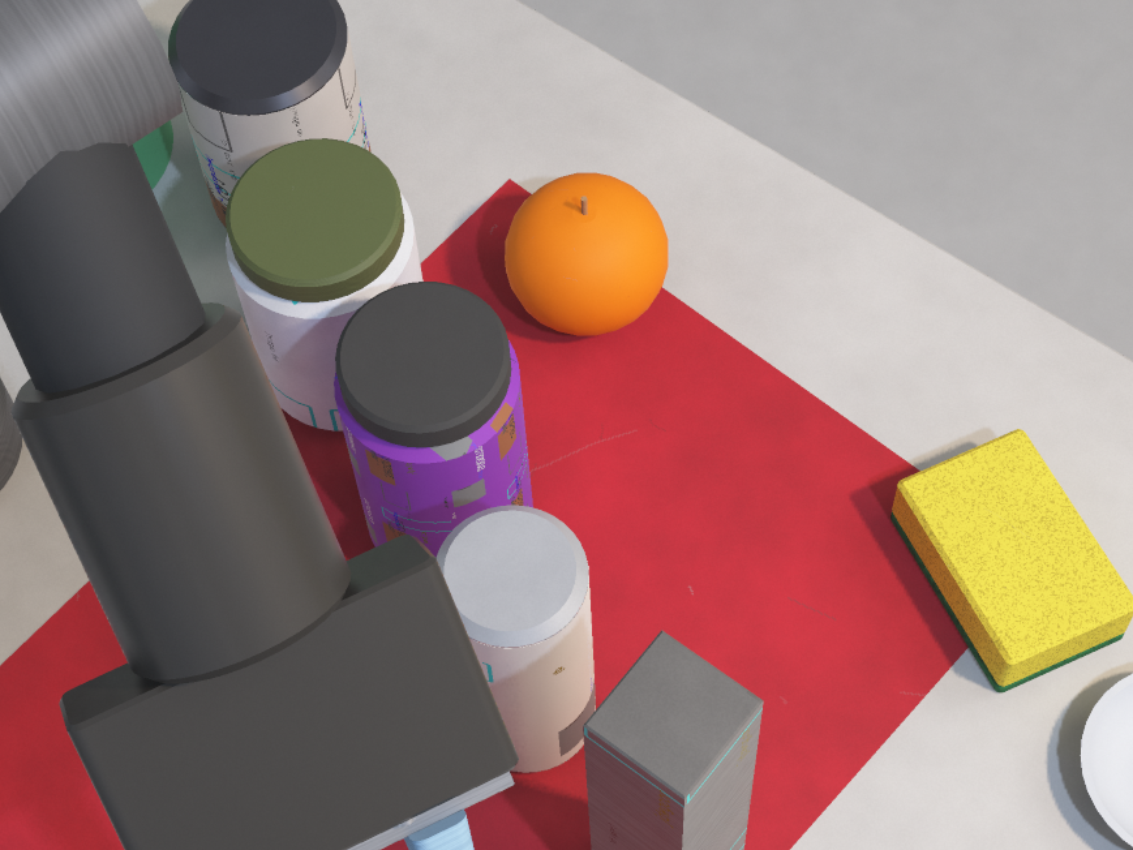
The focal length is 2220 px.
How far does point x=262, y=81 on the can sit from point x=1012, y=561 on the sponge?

roughly 34.7 centimeters

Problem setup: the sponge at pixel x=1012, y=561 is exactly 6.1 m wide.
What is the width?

About 6.1 centimeters, going by the photo. Is 6.1 m a typo?

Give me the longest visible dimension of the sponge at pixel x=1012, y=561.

roughly 8.9 centimeters

